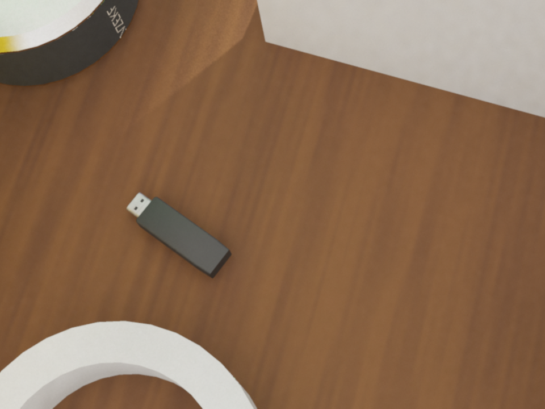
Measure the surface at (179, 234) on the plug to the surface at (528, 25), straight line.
Straight line: 5.3 in.
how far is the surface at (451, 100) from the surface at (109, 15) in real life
I'd say 5.2 in.
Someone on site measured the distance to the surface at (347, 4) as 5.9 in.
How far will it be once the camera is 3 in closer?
Going by the figure you gave, it's 2.9 in.
